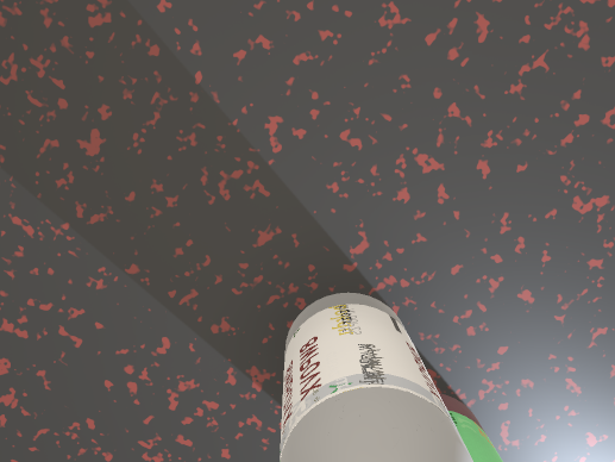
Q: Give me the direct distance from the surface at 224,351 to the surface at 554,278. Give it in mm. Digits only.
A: 153
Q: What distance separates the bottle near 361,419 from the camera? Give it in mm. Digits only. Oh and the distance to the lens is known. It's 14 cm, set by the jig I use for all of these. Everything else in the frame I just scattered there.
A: 140
